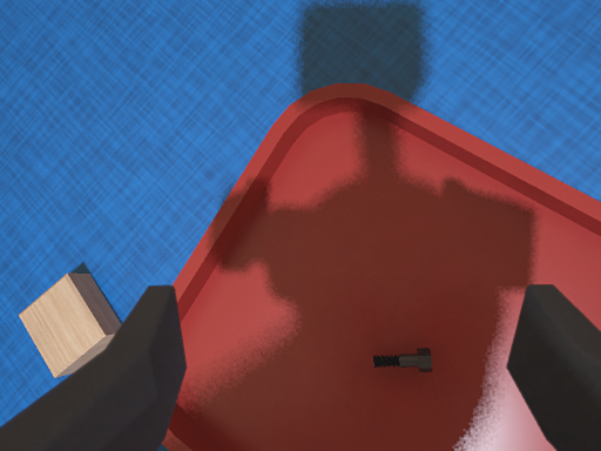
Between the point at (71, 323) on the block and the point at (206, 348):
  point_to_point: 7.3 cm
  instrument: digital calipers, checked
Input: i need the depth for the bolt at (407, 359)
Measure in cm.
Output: The camera is 22.1 centimeters from the bolt at (407, 359).
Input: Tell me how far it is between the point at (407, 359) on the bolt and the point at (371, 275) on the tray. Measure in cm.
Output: Straight line: 4.4 centimeters.
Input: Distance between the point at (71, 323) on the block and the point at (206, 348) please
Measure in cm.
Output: Based on your figure, 7.3 centimeters.
